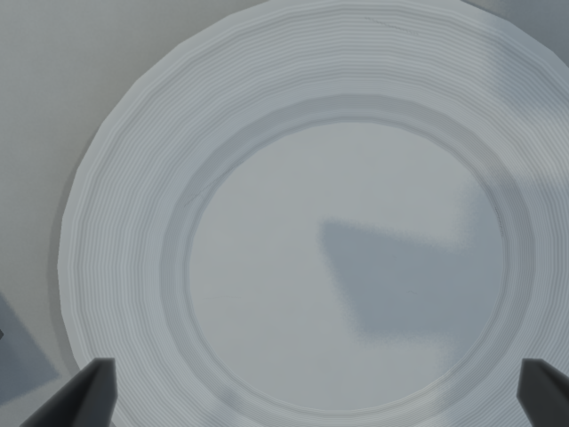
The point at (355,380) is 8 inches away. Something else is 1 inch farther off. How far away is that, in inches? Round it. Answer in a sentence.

Going by the figure you gave, it's 9 inches.

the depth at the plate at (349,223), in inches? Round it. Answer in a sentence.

The distance from the camera to the plate at (349,223) is 7 inches.

